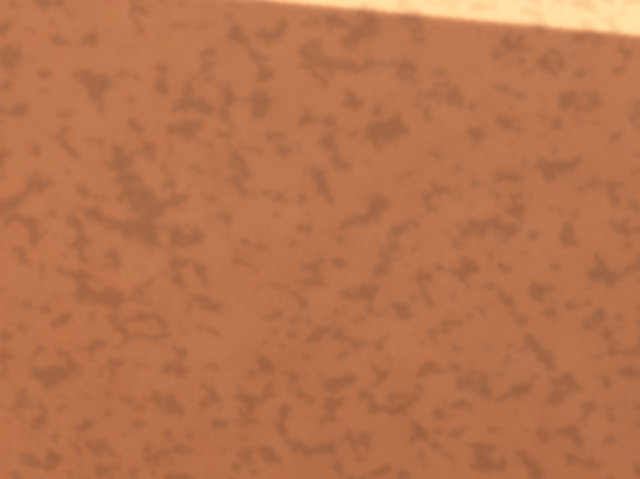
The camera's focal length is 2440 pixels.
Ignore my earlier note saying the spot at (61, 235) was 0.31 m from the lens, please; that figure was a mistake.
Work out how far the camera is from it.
about 0.24 m
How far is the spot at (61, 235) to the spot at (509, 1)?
about 0.05 m
